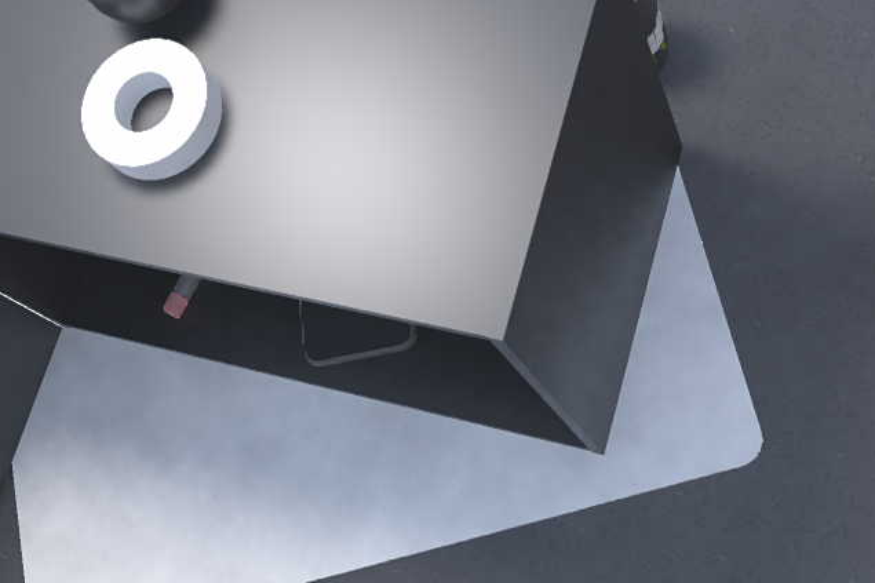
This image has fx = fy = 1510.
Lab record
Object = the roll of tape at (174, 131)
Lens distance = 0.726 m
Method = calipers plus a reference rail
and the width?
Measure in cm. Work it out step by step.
Distance from the camera ≈ 72.6 cm (your figure)
Edge pixels: (104, 157), (200, 62)
Size in pixels = √((200 − 104)² + (157 − 62)²) = 135 px
Actual size = distance from the camera × size in pixels / focal length = 72.6 × 135 / 1510 = 6.5 cm
